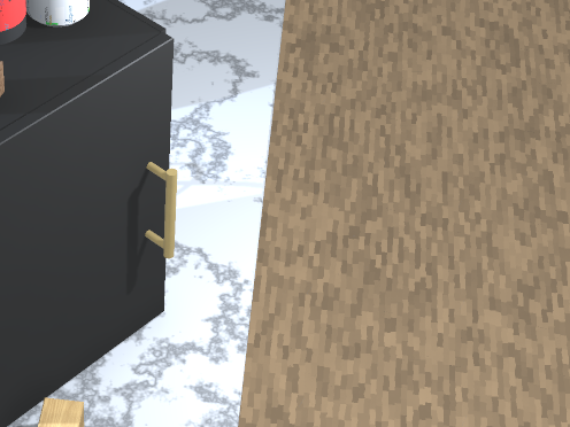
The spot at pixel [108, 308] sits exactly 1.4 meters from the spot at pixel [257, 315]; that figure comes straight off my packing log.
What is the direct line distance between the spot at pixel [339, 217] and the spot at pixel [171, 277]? 1.49 meters
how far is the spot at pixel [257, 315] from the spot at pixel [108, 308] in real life Straight line: 1.4 meters.
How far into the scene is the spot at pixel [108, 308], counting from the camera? The depth is 2.09 meters.
